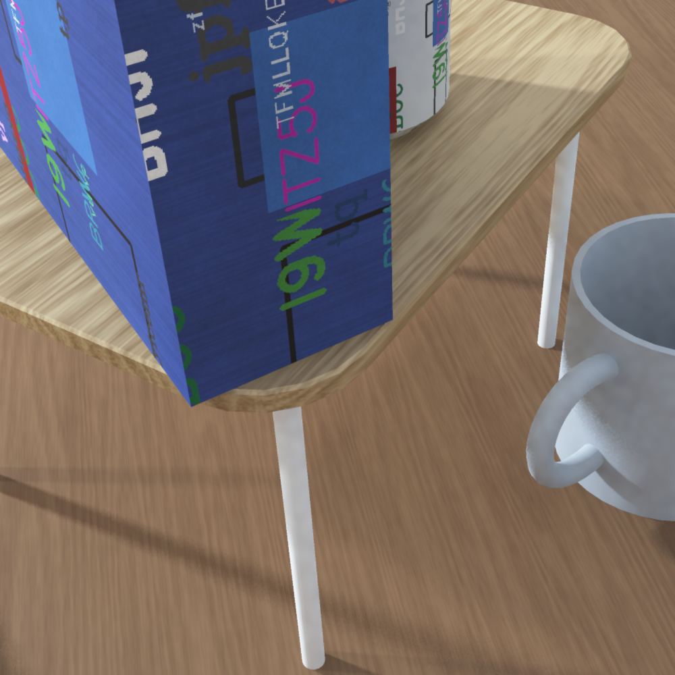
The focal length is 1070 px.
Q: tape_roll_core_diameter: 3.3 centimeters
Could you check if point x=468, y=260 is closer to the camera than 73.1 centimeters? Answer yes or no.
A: Yes.
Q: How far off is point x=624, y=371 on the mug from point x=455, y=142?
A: Roughly 10.3 centimeters.
